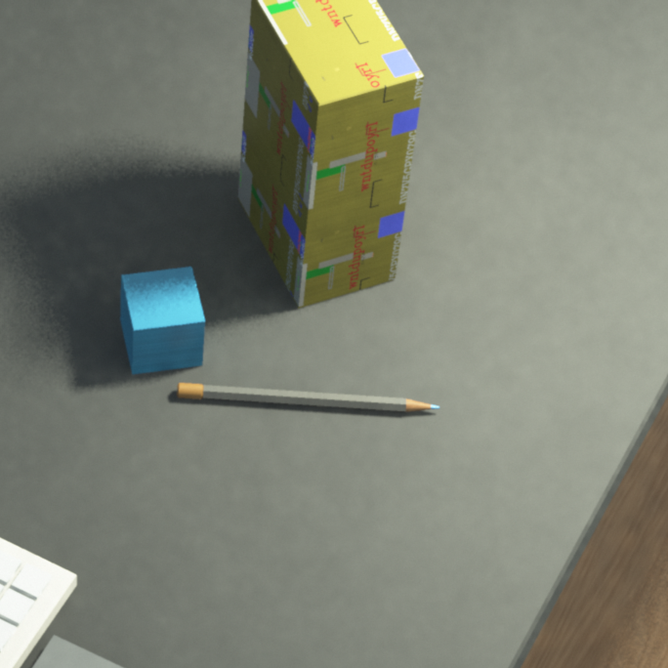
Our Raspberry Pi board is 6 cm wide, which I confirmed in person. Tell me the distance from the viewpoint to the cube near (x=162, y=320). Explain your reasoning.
Physical size: about 4.6 cm
Endpoints: (122, 325), (202, 315)
Size in the image = sqrt((202 - 122)^2 + (325 - 315)^2) = 81 px
Focal length: about 2720 px
Depth = focal length * physical size / size in the image = 2720 * 4.6 / 81 = 154.5 cm
